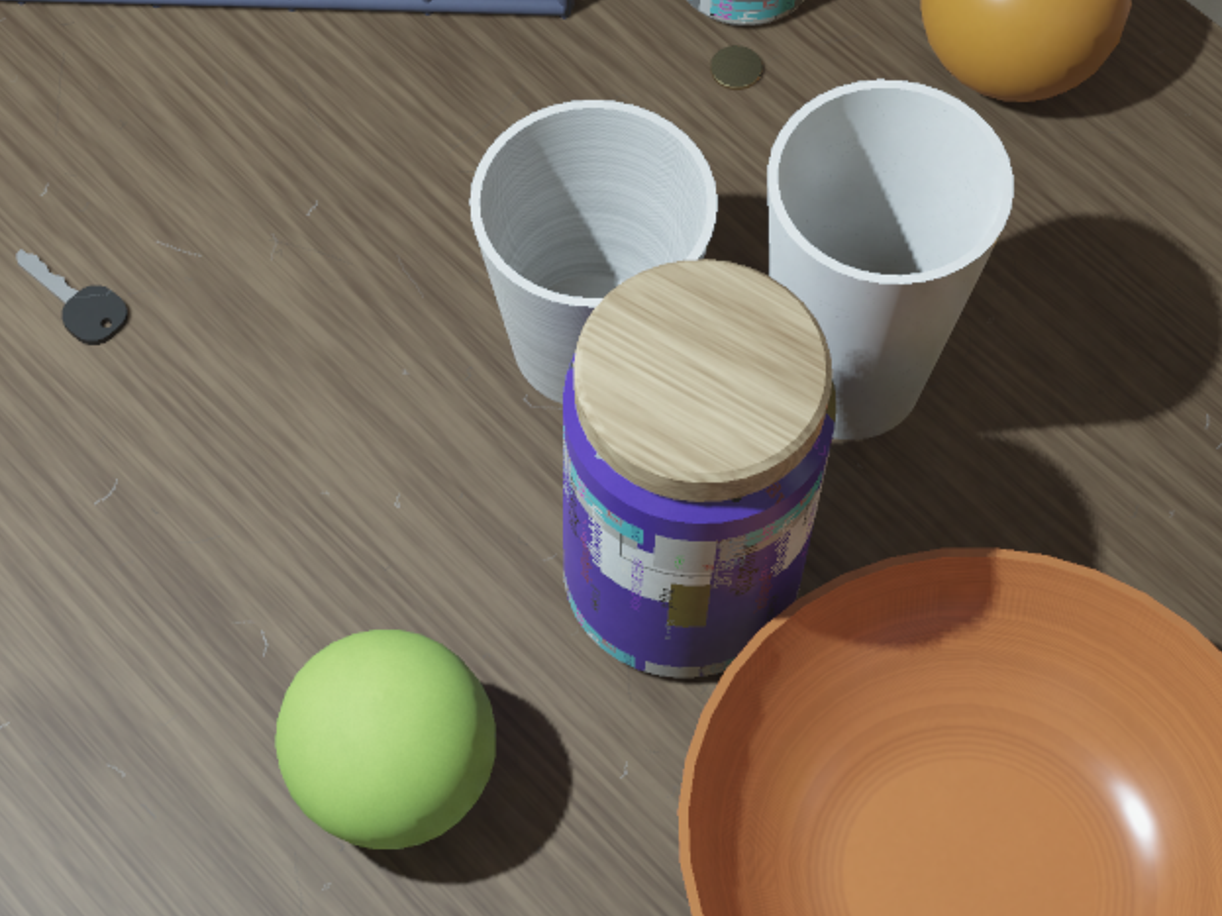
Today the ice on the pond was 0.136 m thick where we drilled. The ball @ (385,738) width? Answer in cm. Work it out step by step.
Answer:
Distance from the camera ~ 67.1 cm
Endpoints: (308, 816), (463, 661)
Size in the image = sqrt((463 - 308)**2 + (816 - 661)**2) = 219 px
Focal length ~ 2270 px
Real size = distance from the camera * size in the image / focal length = 67.1 * 219 / 2270 = 6.5 cm
